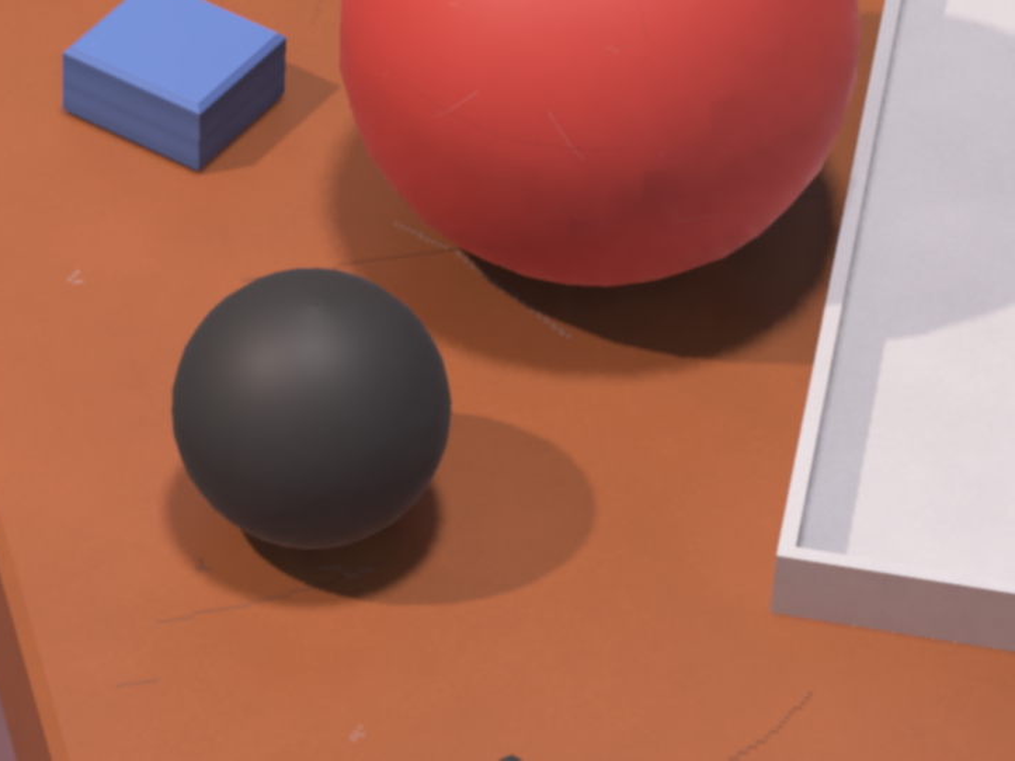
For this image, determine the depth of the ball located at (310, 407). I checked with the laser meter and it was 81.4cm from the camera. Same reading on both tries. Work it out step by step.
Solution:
Distance = 81.4 cm, as given
Answer: 81.4 cm
